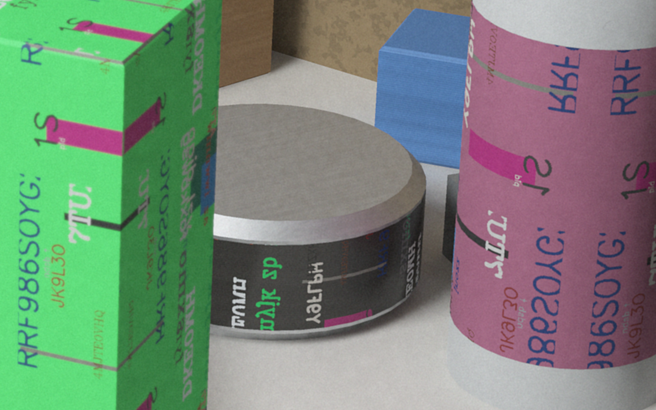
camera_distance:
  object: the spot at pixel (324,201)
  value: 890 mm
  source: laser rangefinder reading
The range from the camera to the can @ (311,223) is 879 mm.
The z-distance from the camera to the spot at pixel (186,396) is 646 mm.
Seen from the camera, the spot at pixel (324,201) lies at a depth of 890 mm.
